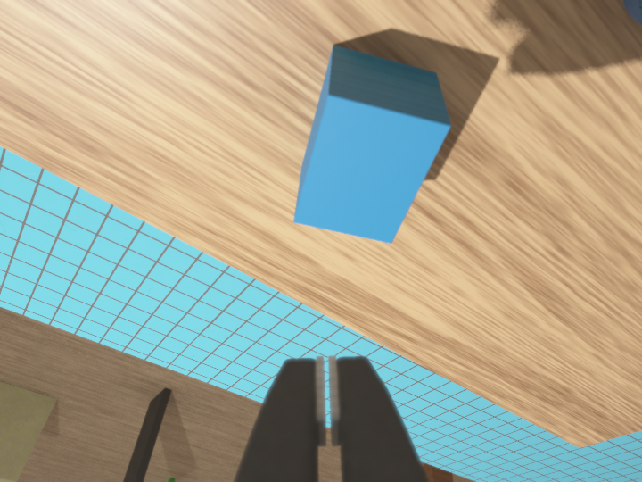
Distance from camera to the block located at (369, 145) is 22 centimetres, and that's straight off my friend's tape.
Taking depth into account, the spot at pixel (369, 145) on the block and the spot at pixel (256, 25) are 9 centimetres apart.
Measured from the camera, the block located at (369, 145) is 22 centimetres away.
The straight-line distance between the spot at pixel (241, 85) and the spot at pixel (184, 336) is 28.1 centimetres.
